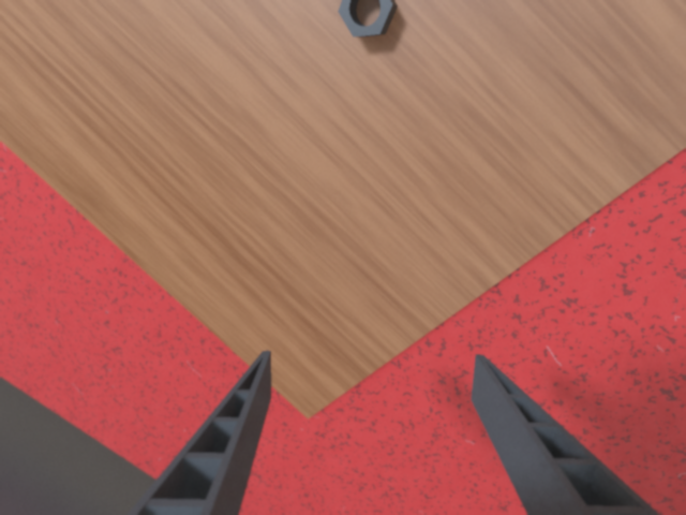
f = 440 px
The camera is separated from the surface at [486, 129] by 185 mm.
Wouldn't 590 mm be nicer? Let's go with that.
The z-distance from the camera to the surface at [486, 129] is 185 mm.
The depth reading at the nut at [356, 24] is 175 mm.
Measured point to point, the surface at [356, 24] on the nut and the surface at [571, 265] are 140 mm apart.
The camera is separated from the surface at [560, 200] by 188 mm.
